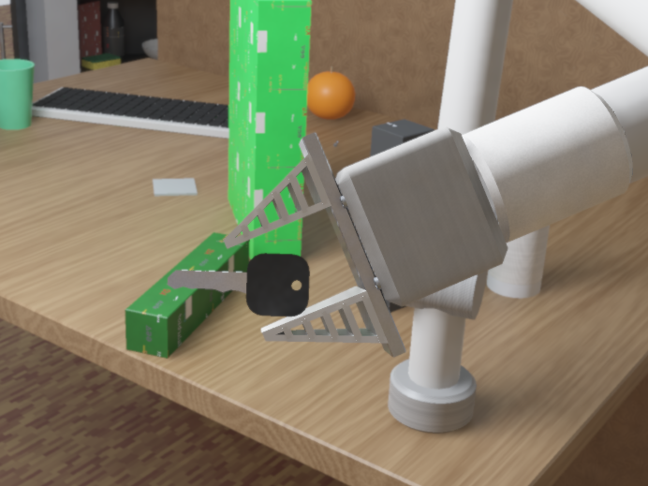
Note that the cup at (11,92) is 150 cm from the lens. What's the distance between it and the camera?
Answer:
150 cm.
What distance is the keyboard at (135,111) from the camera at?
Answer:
158.7 cm.
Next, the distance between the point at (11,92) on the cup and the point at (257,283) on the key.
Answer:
120.1 cm.
